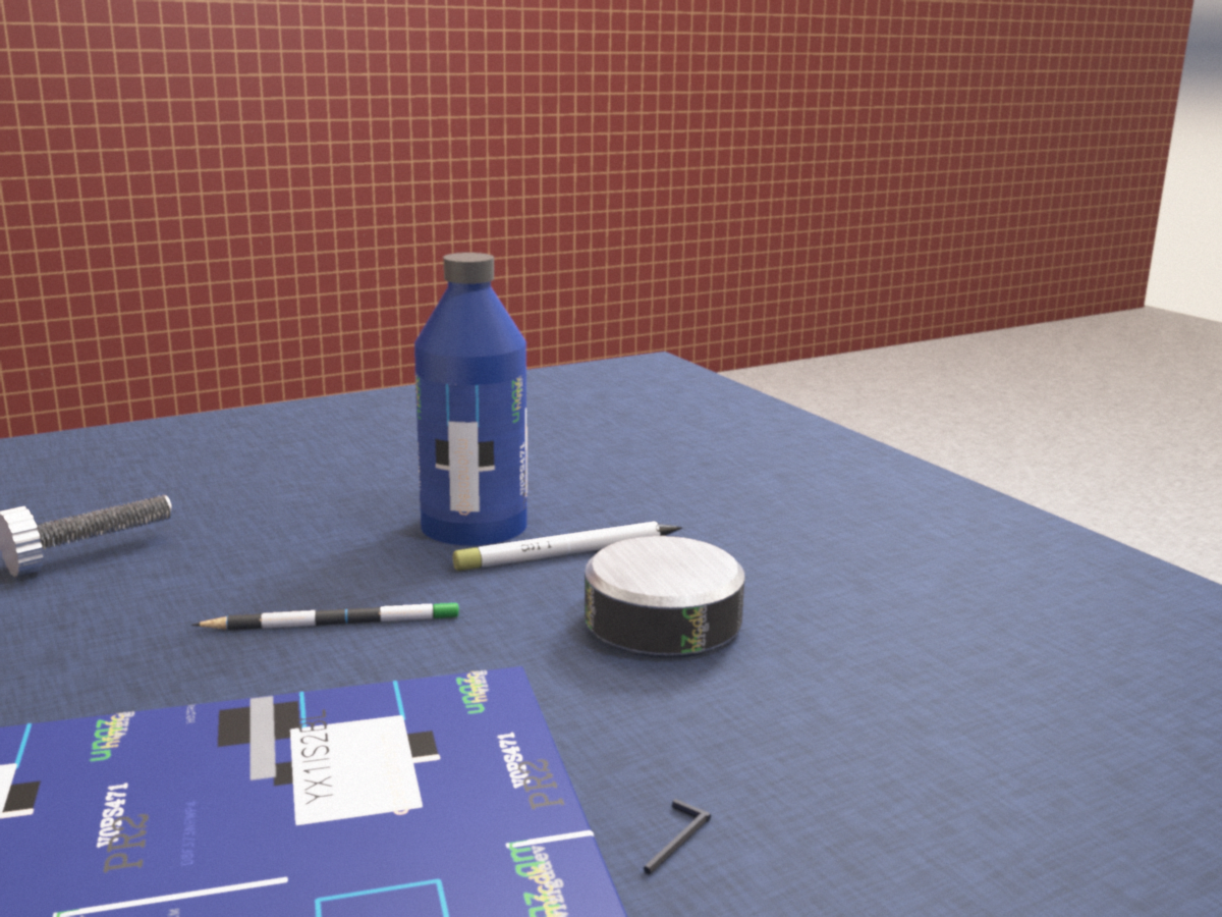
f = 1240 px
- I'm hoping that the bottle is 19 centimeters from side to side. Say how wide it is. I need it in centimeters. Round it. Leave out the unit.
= 7
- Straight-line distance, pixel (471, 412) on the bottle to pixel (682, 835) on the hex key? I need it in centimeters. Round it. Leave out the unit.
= 32
